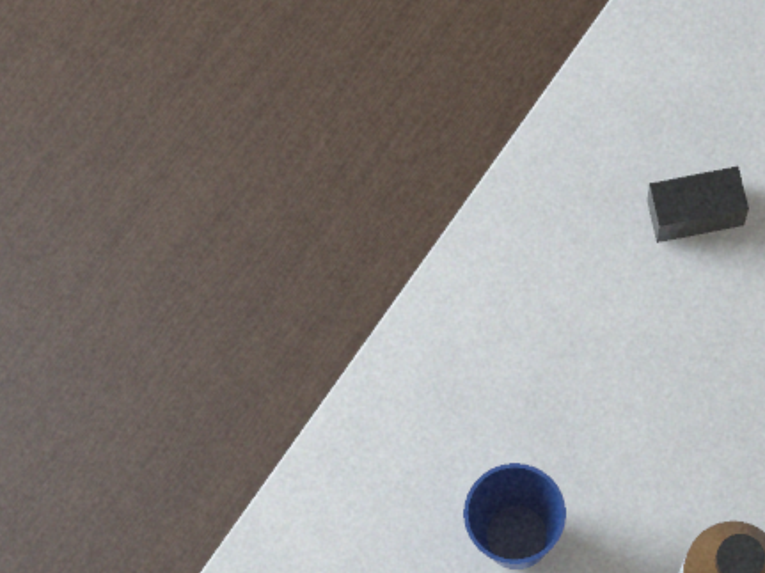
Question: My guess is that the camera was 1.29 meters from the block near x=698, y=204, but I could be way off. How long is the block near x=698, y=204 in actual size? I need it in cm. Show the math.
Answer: Depth ≈ 141.6 cm
Edges: (649, 213), (743, 195)
Apparent size = √((743 - 649)² + (213 - 195)²) = 96 px
Focal length ≈ 2020 px
Physical size = depth · apparent size / focal length = 141.6 · 96 / 2020 = 6.7 cm
